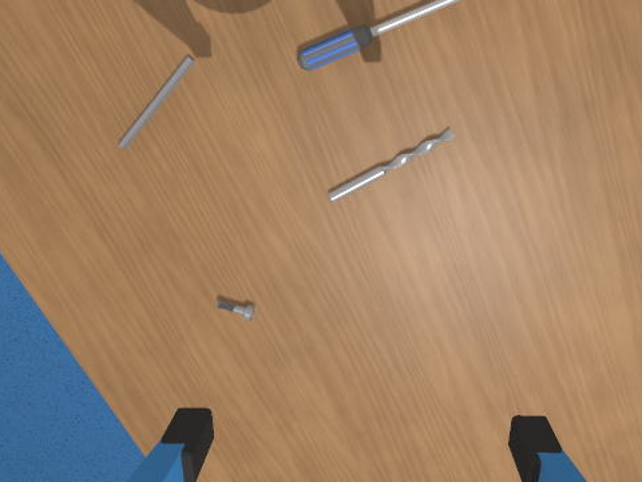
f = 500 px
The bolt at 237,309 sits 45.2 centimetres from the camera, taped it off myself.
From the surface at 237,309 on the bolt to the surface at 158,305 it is 7.7 centimetres.
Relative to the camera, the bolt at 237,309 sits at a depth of 45.2 centimetres.
